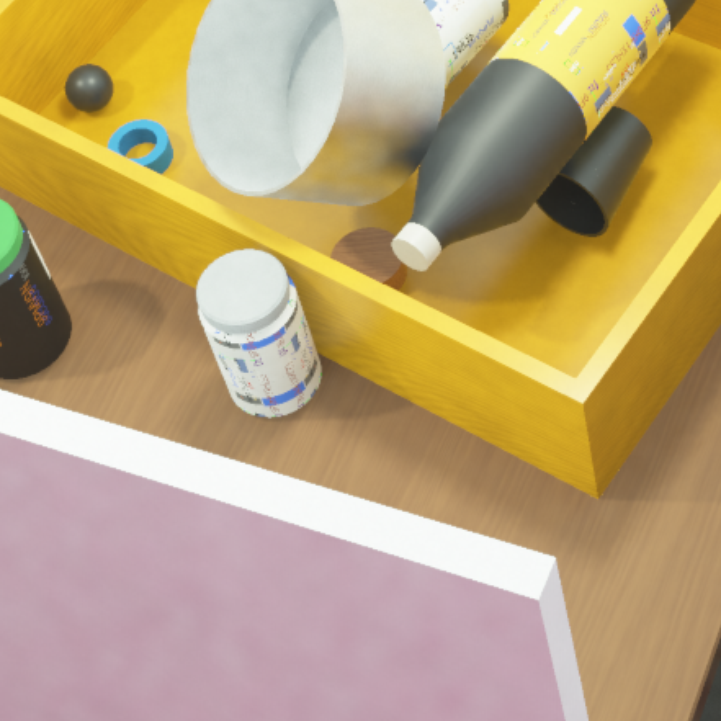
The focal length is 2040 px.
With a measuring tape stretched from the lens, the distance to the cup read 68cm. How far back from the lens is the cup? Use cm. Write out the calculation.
Distance = 68.0 cm (from the question)
So the depth is 68.0 cm.
